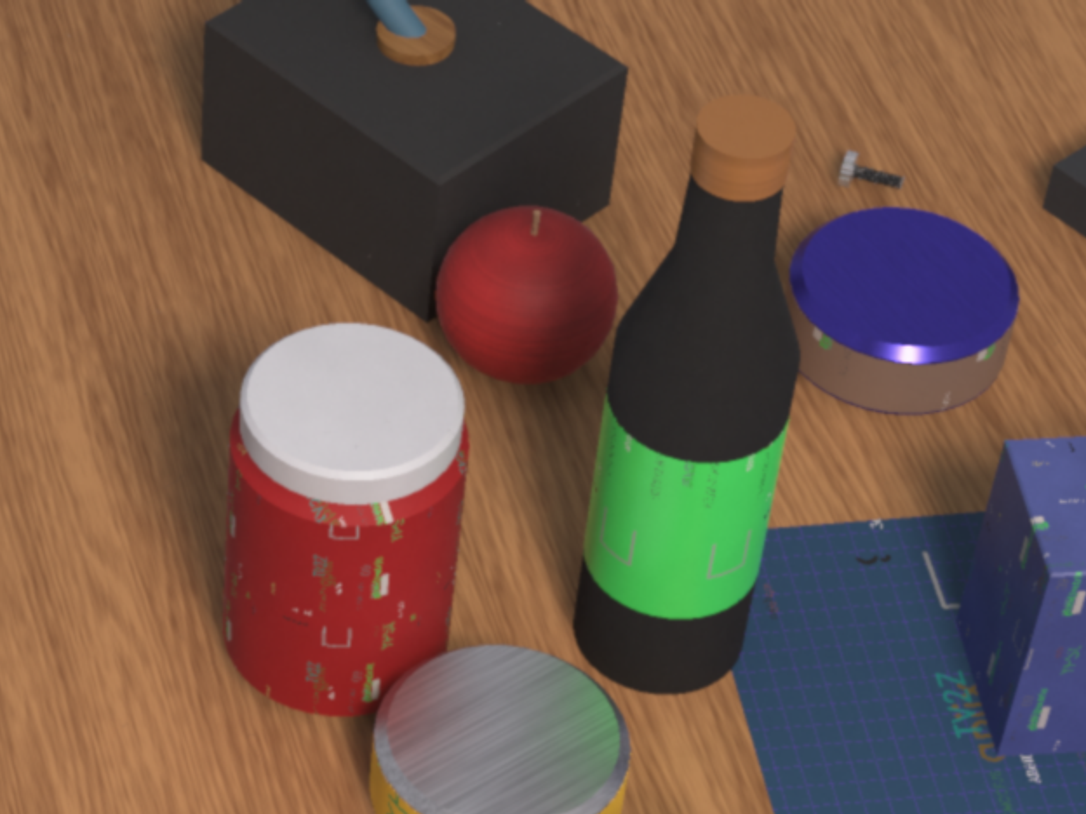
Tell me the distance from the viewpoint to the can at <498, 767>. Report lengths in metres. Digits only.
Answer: 1.157
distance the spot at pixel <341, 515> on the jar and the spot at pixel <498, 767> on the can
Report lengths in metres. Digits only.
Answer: 0.099
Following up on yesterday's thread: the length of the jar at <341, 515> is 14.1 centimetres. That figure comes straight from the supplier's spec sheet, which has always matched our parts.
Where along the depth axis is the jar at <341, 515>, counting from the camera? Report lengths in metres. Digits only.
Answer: 1.18
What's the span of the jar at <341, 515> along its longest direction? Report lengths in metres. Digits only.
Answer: 0.141
